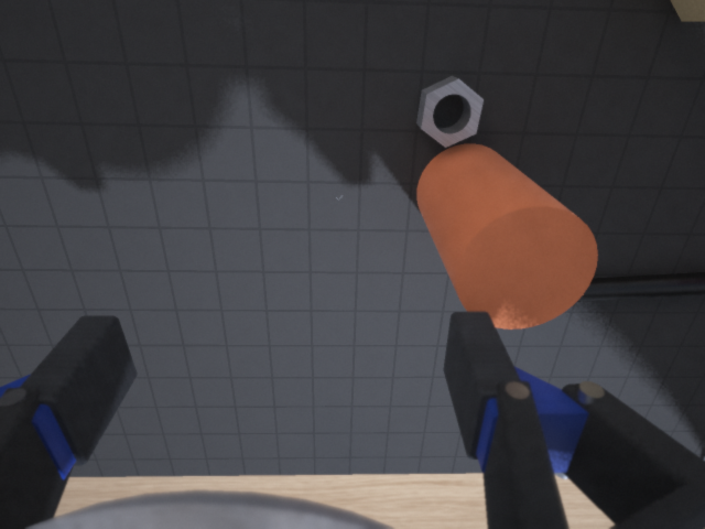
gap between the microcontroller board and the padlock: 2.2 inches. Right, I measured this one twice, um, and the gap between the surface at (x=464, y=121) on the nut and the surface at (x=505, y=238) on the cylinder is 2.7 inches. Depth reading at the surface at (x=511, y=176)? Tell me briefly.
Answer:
That's 5.6 inches.
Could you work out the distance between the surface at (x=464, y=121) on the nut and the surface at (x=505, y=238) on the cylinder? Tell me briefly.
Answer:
Straight line: 2.7 inches.
